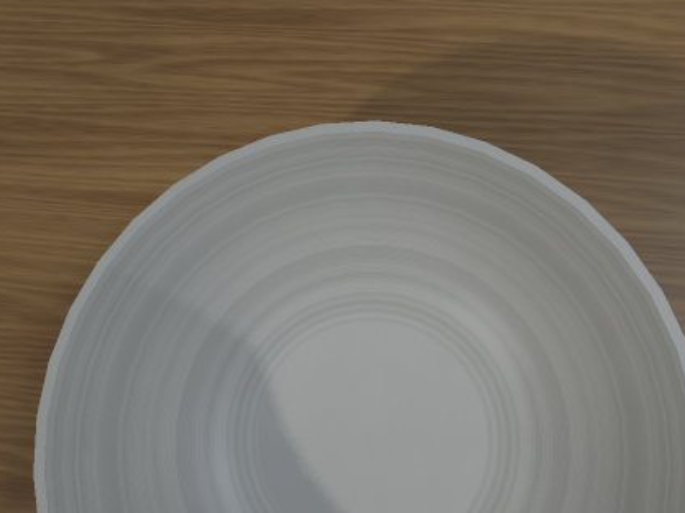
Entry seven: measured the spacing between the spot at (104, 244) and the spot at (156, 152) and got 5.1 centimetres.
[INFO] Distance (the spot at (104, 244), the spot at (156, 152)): 5.1 centimetres.
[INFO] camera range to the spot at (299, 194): 30.8 centimetres.
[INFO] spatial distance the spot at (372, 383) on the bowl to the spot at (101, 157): 17.2 centimetres.
